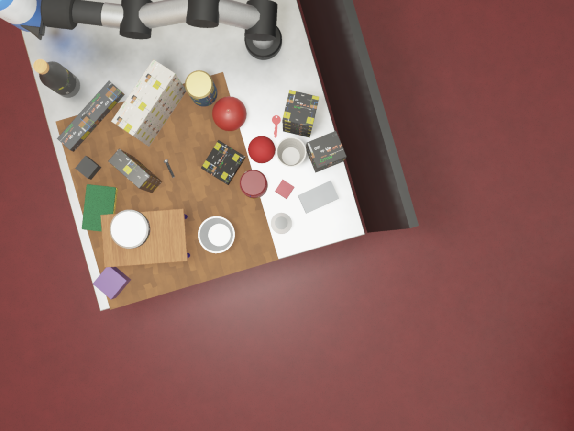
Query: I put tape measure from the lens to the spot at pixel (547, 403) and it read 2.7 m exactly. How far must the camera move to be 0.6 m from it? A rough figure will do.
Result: 2.1 m
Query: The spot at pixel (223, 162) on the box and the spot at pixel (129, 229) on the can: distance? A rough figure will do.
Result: About 0.3 m
